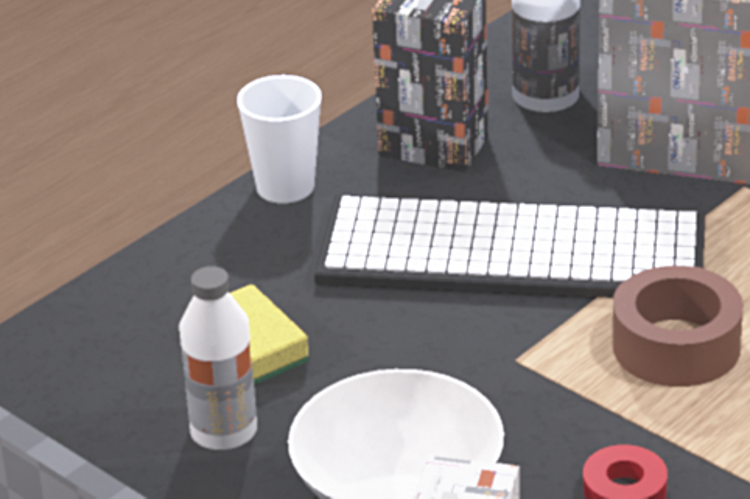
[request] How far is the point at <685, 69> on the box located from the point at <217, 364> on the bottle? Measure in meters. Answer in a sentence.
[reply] From the point at <685, 69> on the box to the point at <217, 364> on the bottle it is 0.58 meters.
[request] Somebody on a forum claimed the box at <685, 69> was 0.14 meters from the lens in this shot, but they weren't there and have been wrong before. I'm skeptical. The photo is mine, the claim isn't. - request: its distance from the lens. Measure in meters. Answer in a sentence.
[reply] The box at <685, 69> has a depth from the camera of 2.36 meters.
